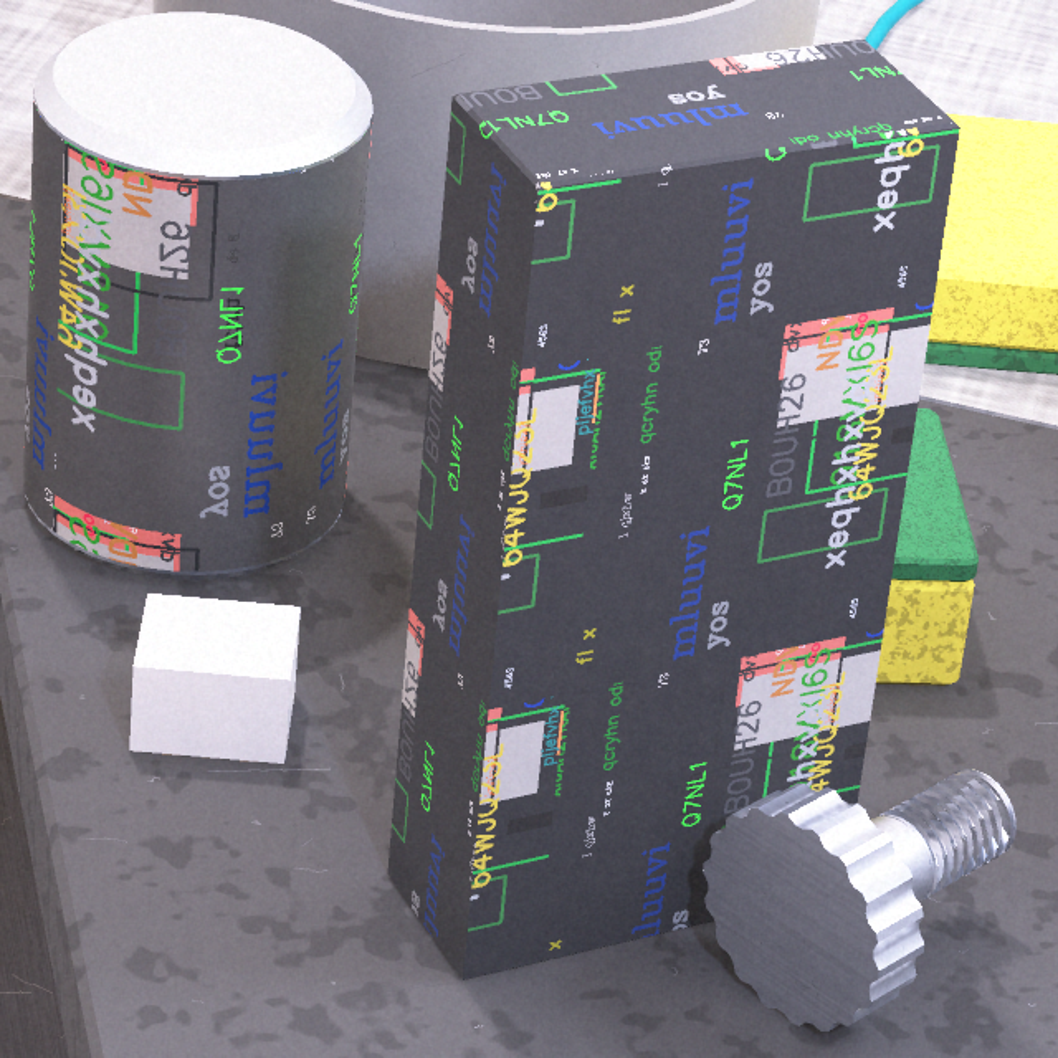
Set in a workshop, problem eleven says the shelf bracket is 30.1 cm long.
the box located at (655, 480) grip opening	9.6 cm.
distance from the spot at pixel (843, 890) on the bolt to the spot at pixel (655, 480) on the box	9.1 cm.
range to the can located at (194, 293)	95.4 cm.
